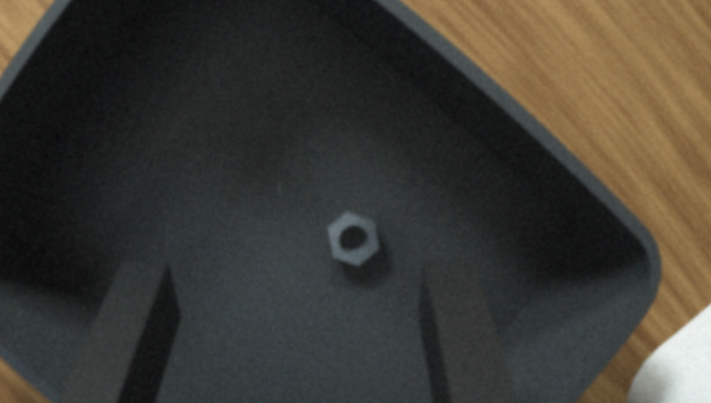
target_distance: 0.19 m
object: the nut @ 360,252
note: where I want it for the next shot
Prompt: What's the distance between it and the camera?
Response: 0.196 m

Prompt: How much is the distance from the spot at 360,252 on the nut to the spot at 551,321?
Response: 0.072 m

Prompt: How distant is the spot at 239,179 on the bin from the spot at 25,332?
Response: 0.091 m

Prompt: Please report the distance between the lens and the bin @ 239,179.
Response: 0.196 m

